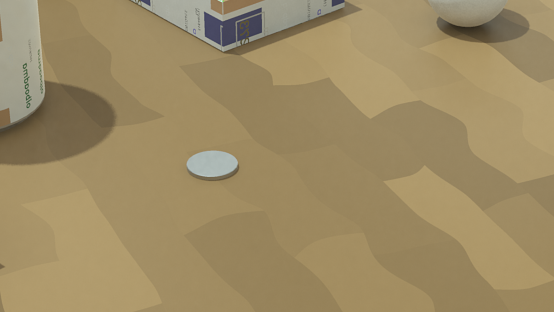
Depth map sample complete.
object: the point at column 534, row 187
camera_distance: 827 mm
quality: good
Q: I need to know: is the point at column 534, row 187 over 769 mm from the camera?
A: yes
